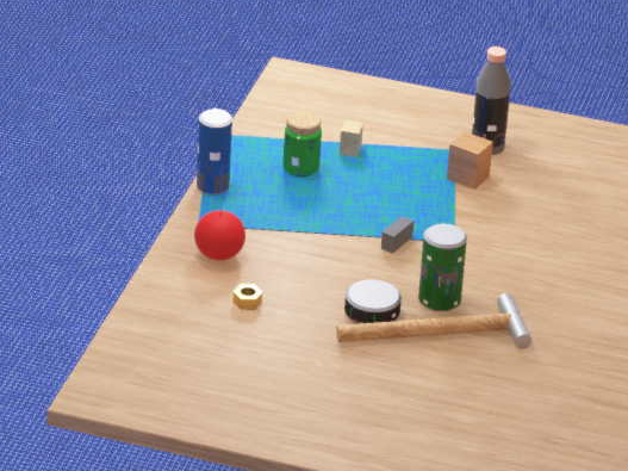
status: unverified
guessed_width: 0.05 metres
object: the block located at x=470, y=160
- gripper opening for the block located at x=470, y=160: 0.07 metres
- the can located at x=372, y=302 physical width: 0.08 metres
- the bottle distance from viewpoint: 5.21 metres
